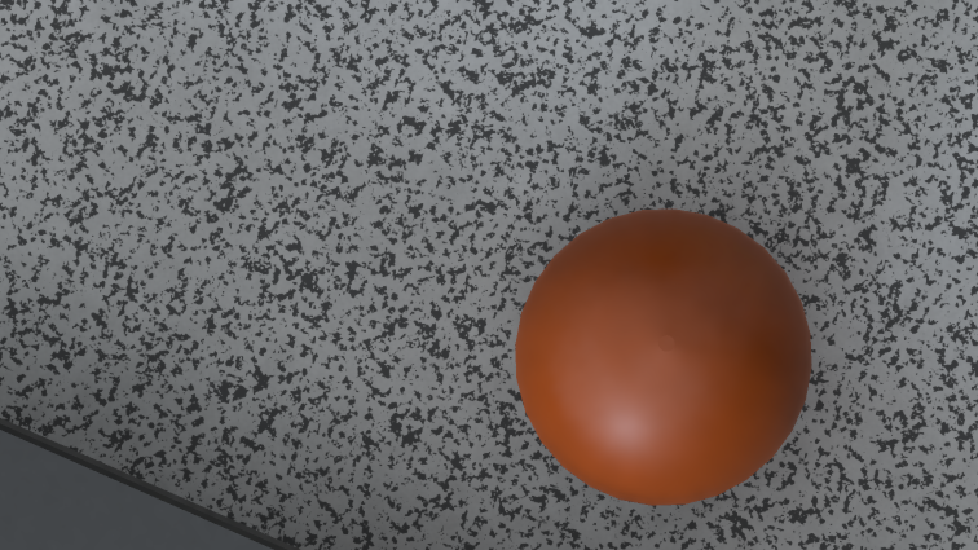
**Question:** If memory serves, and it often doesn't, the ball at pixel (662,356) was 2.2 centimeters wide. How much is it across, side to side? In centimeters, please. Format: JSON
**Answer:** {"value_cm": 4.4}

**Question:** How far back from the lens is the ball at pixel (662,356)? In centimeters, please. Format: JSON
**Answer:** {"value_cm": 41.1}

